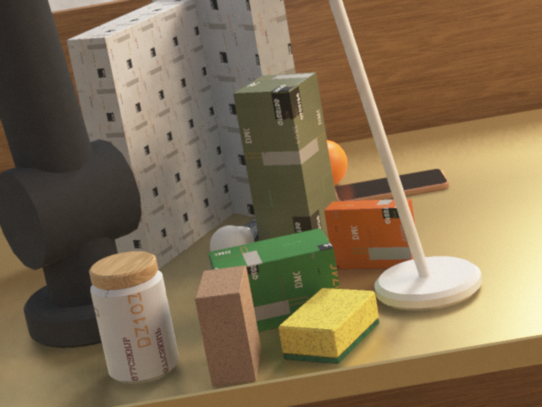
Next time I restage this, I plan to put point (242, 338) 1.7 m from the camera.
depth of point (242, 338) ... 1.27 m
